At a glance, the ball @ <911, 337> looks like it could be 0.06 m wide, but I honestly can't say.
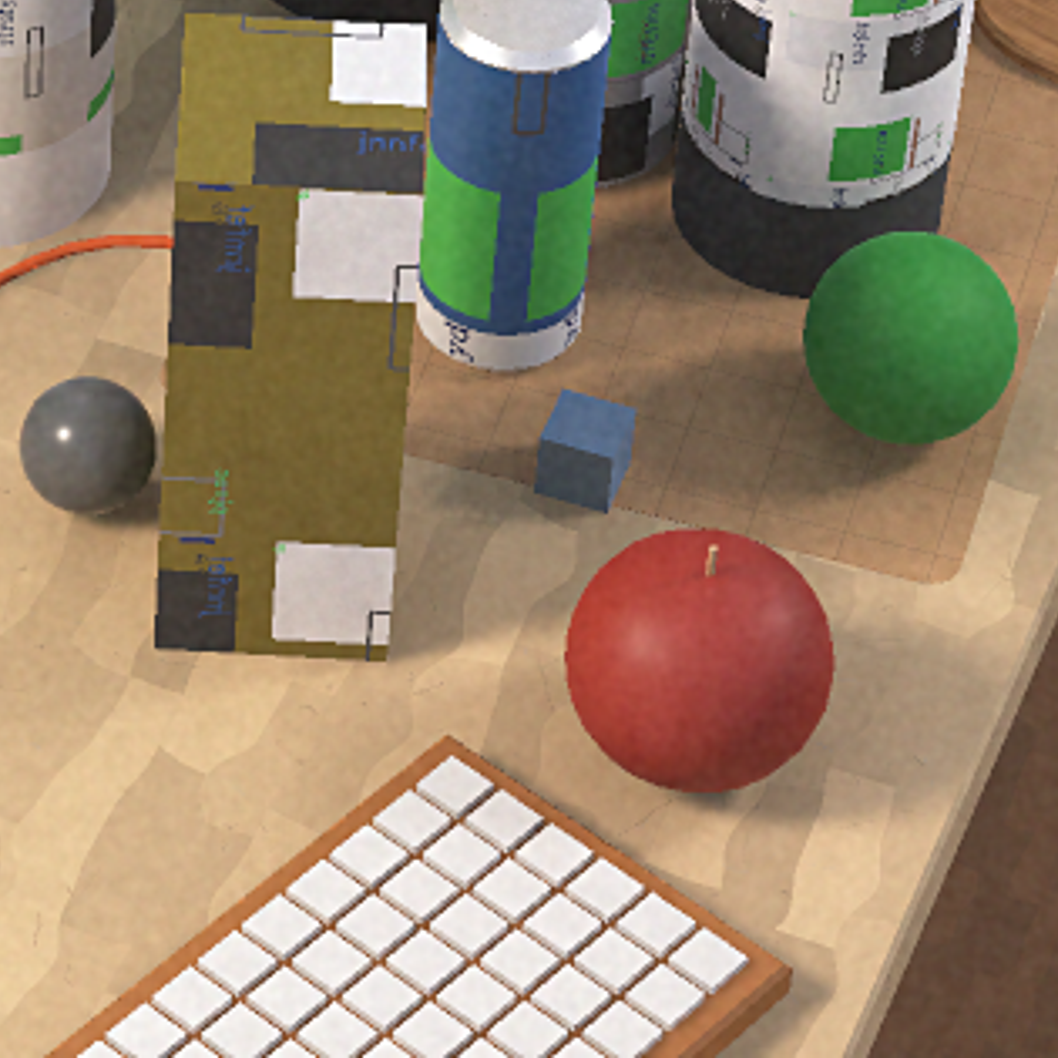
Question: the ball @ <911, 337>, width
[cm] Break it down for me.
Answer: Distance ~ 191.8 cm
Edge pixels: (804, 339), (1016, 339)
Apparent size = 1016 - 804 = 212 px
Focal length ~ 6190 px
True size = distance * apparent size / focal length = 191.8 * 212 / 6190 = 6.6 cm
